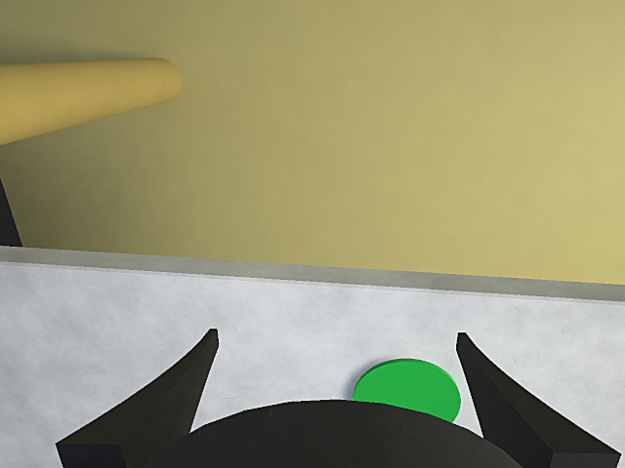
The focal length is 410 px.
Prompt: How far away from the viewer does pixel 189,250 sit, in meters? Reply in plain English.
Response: Roughly 1.078 meters from the viewpoint.

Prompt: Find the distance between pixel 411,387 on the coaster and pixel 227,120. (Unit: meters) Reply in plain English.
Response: 0.752 meters

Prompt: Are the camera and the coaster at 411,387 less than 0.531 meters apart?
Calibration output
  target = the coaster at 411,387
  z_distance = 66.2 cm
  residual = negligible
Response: No

